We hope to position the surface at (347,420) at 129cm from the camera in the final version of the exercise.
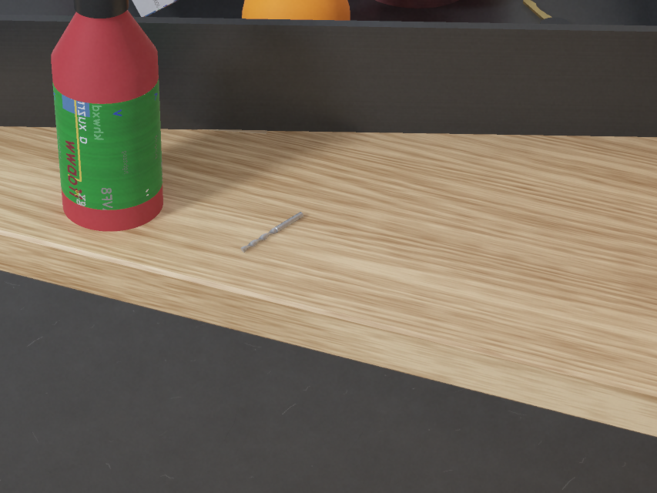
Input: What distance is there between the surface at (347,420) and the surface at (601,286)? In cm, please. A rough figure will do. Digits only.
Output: 92
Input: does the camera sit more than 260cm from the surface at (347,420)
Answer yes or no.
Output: No
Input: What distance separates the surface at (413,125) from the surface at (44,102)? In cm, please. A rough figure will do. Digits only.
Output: 23
